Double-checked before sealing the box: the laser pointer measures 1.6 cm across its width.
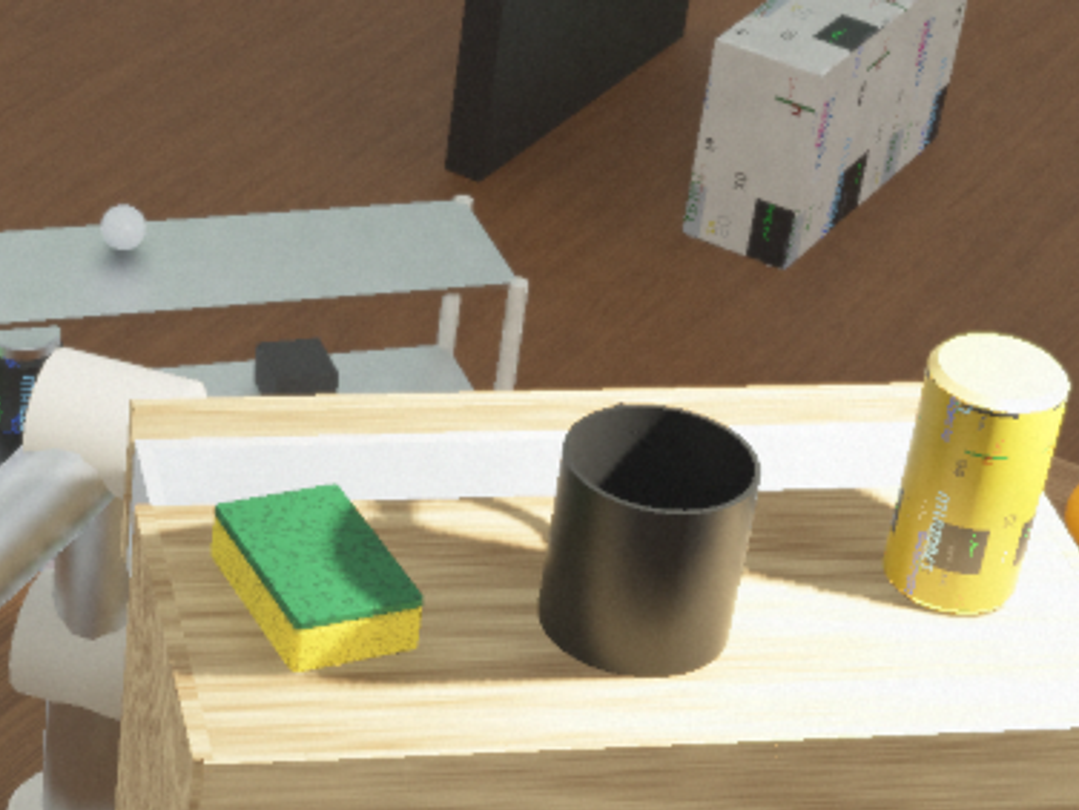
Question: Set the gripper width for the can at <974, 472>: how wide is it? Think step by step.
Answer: Distance from the camera: about 154.6 cm
Edges: (908, 459), (1039, 489)
Size in the image = sqrt((1039 - 908)^2 + (489 - 459)^2) = 134 px
Focal length: about 3290 px
Physical size = distance from the camera * size in the image / focal length = 154.6 * 134 / 3290 = 6.3 cm
